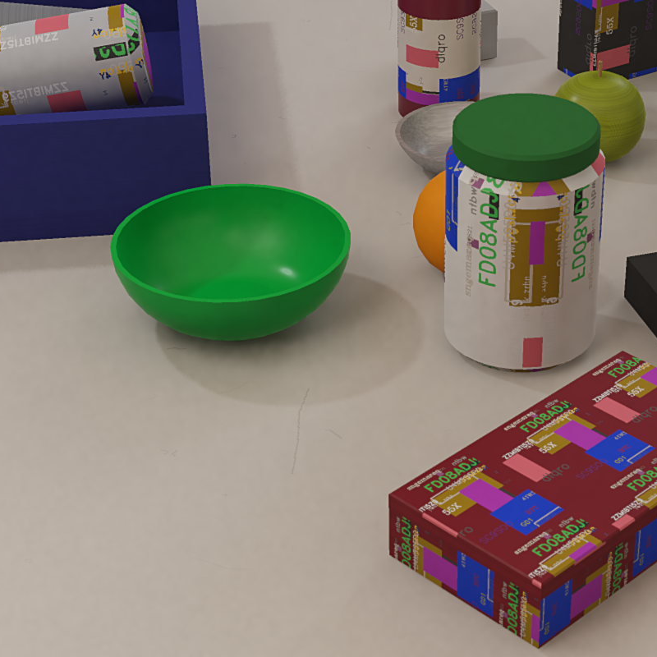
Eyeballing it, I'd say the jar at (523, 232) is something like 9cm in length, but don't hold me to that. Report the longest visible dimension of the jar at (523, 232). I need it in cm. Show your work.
Depth ≈ 97.0 cm
Endpoints: (516, 371), (528, 94)
Apparent span = √((528 − 516)² + (371 − 94)²) = 277 px
Focal length ≈ 1880 px
Physical span = depth × apparent span / focal length = 97.0 × 277 / 1880 = 14.3 cm
